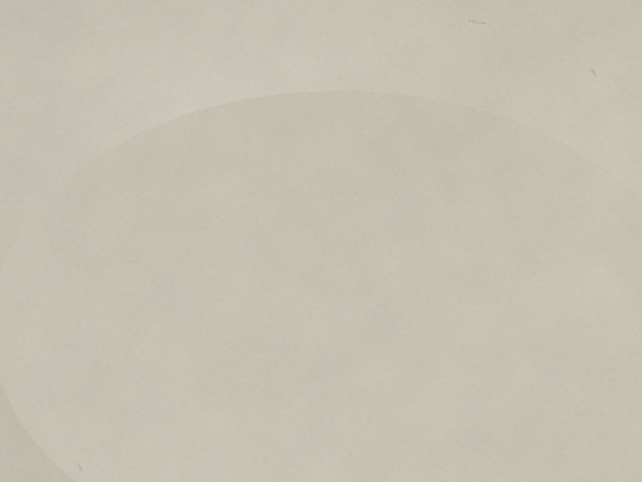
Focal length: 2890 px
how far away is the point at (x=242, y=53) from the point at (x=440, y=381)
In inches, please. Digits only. 3.7
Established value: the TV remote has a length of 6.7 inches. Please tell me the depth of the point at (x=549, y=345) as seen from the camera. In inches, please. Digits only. 19.8
